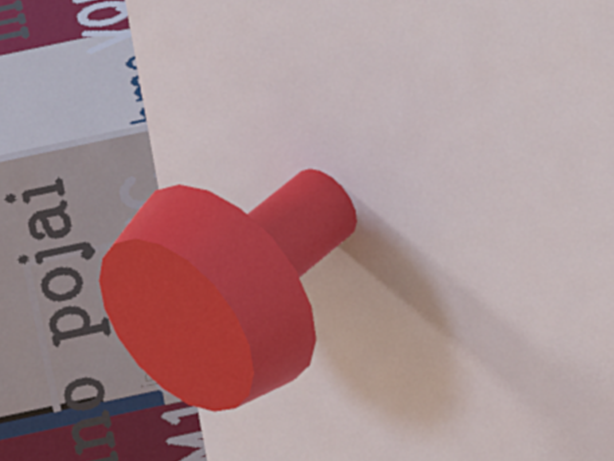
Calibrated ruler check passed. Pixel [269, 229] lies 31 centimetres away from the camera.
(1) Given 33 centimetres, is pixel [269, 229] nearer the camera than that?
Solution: yes
